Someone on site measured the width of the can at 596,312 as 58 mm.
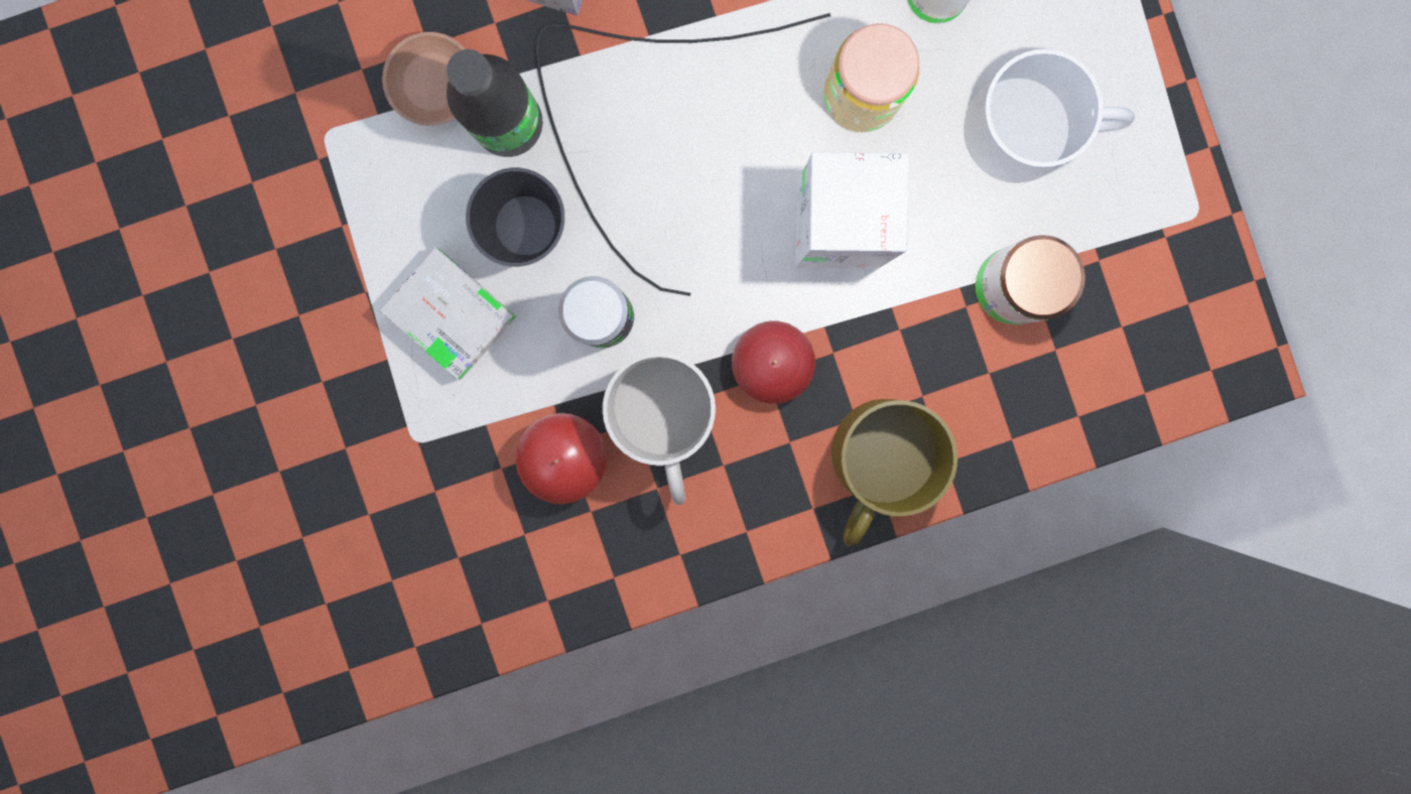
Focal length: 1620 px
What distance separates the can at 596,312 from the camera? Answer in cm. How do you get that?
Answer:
Physical size: about 5.8 cm (your figure)
Endpoints: (568, 286), (622, 340)
Size in the image = sqrt((622 - 568)^2 + (340 - 286)^2) = 76 px
Depth = focal length * physical size / size in the image = 1620 * 5.8 / 76 = 123.6 cm
